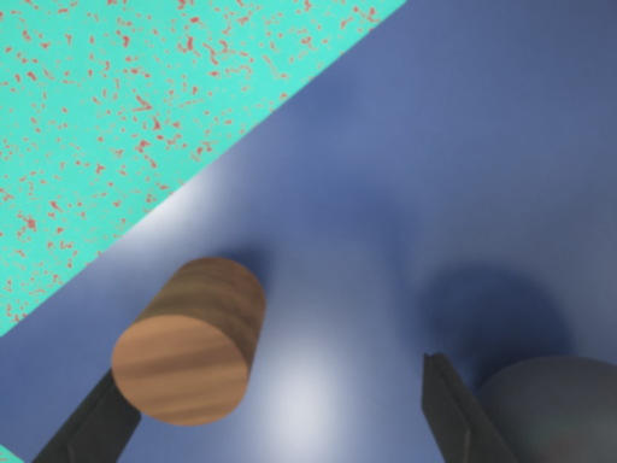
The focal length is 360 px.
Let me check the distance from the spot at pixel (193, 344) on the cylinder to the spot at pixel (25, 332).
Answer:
8.3cm.
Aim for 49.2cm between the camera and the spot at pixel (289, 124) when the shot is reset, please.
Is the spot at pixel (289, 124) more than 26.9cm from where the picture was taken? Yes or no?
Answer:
No.
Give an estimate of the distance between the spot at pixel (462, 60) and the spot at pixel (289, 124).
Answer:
4.8cm.
